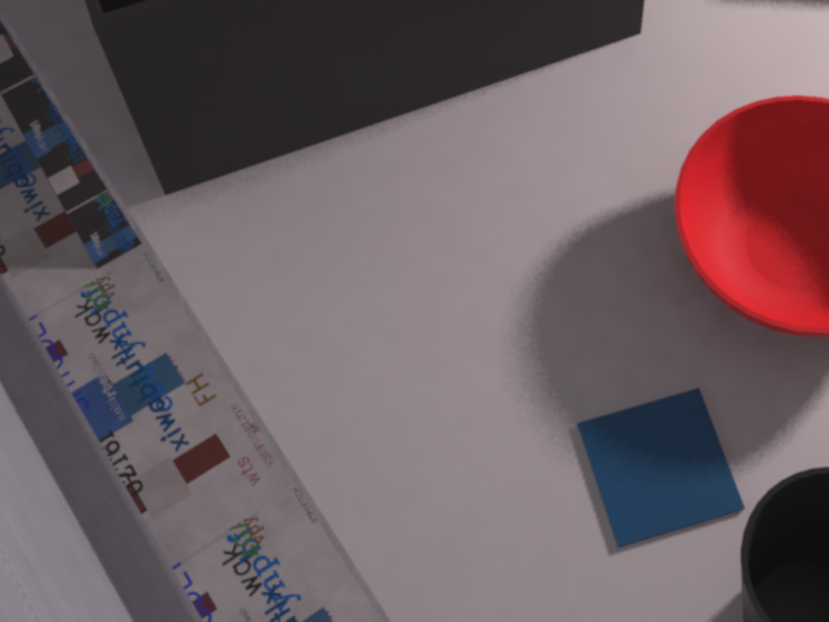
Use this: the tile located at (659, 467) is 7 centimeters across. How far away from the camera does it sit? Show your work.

Real size = 7.0 cm (as stated)
Edges: (598, 486), (721, 446)
Apparent size = √((721 - 598)² + (486 - 446)²) = 129 px
Focal length ≈ 1540 px
Distance = focal length · real size / apparent size = 1540 · 7.0 / 129 = 83.6 cm
